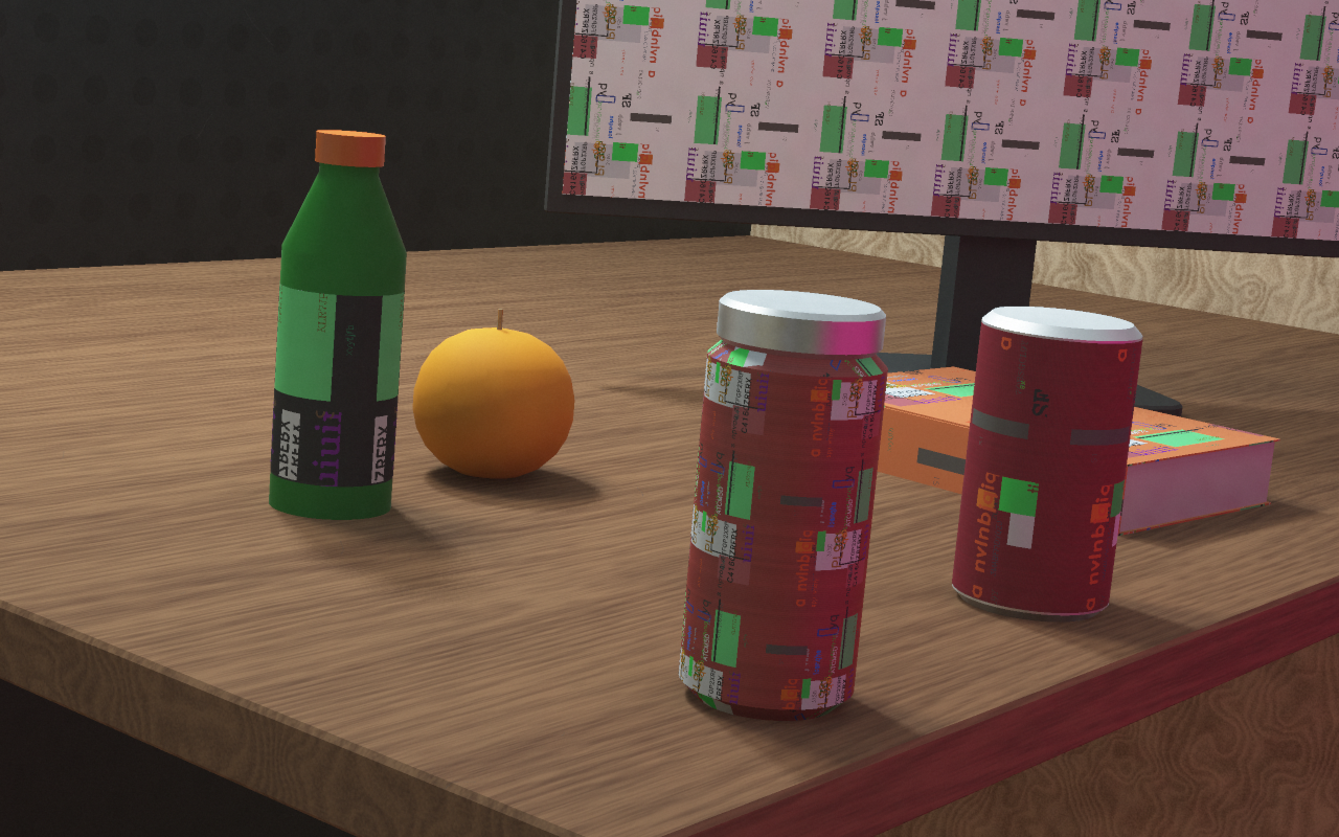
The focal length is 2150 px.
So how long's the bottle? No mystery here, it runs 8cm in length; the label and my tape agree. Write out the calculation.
Actual size = 8.0 cm (given)
So the length is 8.0 cm.
